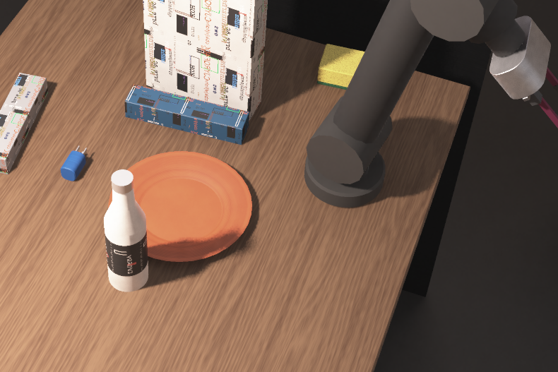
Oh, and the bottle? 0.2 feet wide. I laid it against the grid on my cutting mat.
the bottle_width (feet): 0.2
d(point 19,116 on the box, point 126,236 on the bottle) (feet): 1.3
